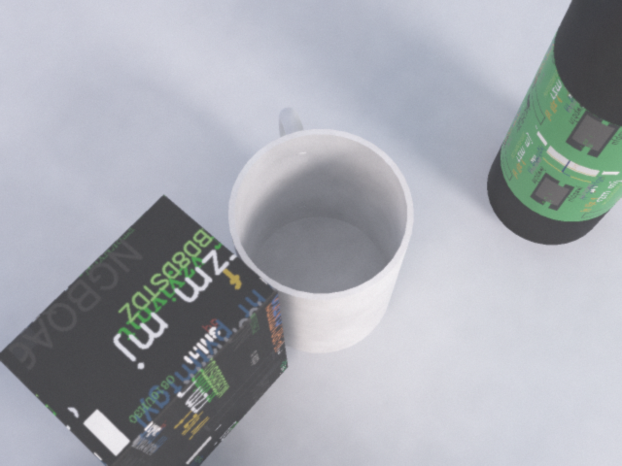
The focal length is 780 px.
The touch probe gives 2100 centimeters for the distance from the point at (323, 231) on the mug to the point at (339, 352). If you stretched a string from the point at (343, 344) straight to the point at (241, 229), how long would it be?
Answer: 9.7 centimeters
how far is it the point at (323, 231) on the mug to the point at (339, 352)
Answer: It looks closer to 7.7 centimeters, so I'd double-check that 2100 centimeters.
